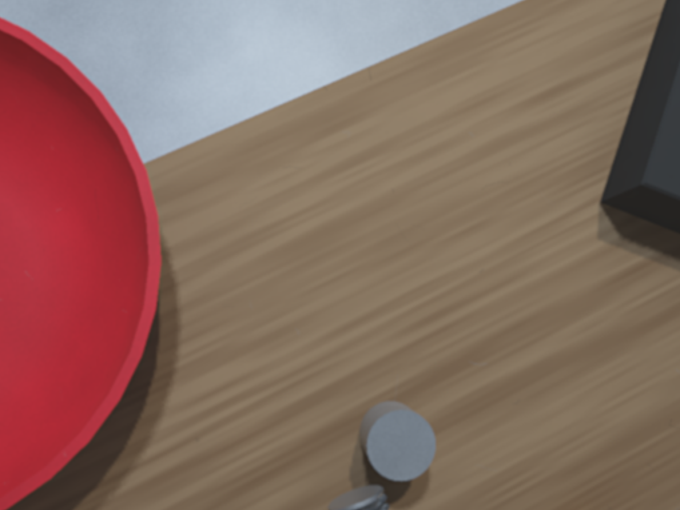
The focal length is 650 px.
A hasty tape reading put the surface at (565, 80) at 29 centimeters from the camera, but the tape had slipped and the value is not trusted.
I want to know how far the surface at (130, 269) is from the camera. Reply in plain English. The camera is separated from the surface at (130, 269) by 18.4 centimeters.
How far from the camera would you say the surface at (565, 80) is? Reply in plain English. In camera coordinates, the surface at (565, 80) has a depth of 21.9 centimeters.
